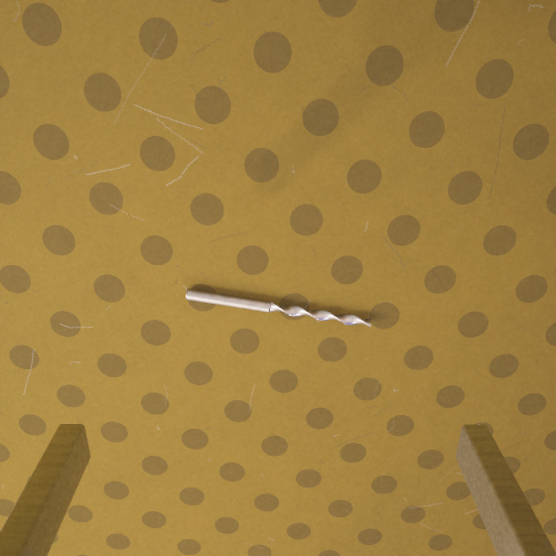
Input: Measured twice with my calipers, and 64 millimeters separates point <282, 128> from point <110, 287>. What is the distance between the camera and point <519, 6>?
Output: 112 millimeters
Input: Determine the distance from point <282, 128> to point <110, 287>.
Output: 64 millimeters
